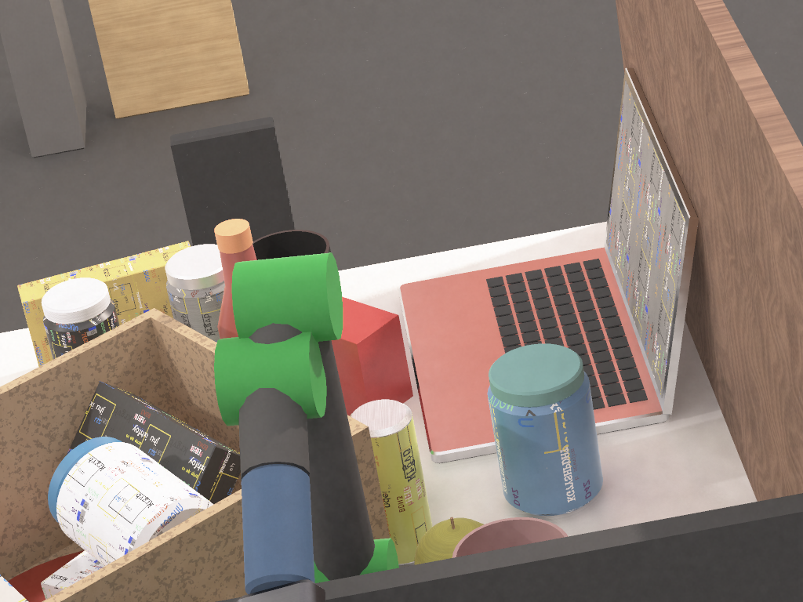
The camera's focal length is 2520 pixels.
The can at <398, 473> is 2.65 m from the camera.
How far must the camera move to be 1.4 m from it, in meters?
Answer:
1.25 m.
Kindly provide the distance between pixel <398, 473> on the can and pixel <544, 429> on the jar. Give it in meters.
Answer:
Around 0.17 m.
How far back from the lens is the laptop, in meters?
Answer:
Around 3.1 m.
